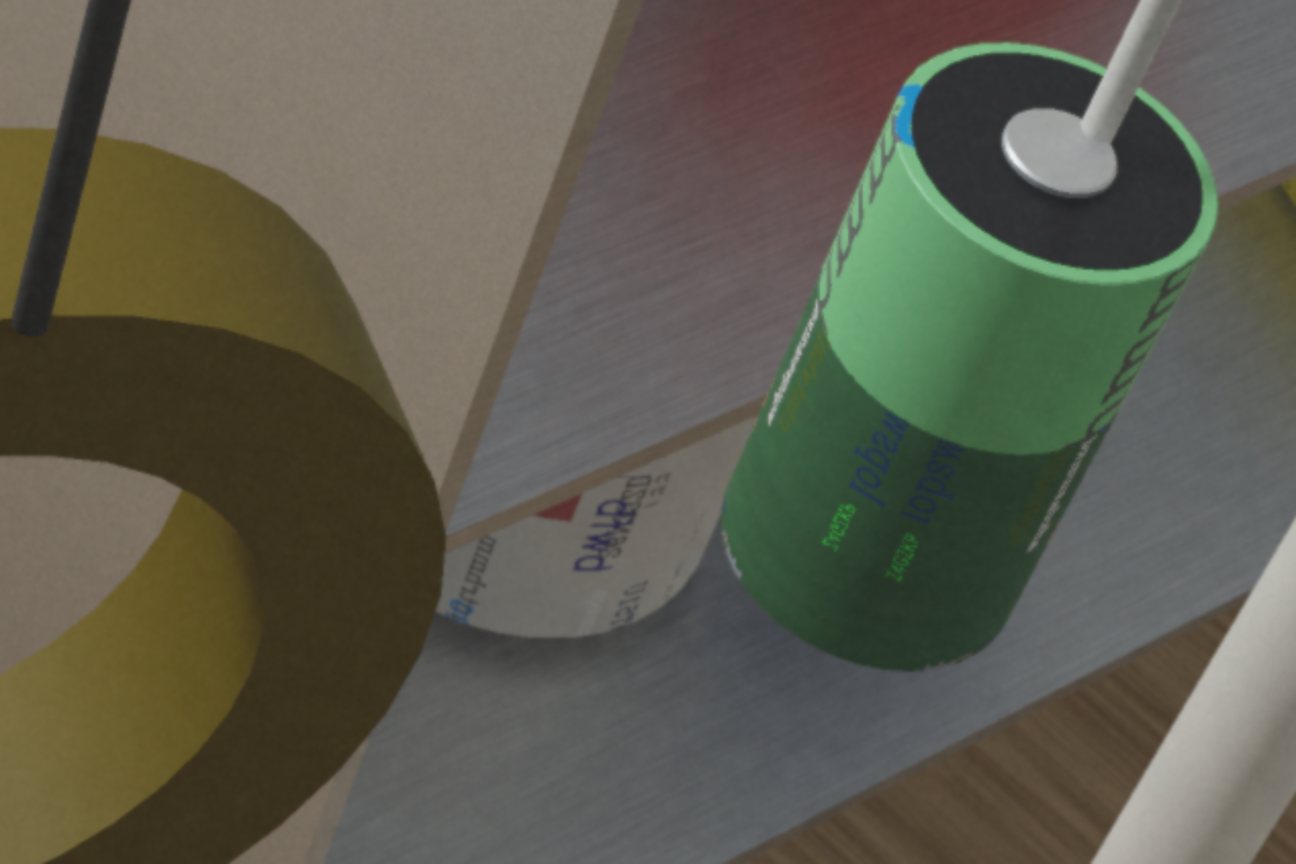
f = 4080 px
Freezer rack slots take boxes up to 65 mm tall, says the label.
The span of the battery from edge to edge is 32 mm.
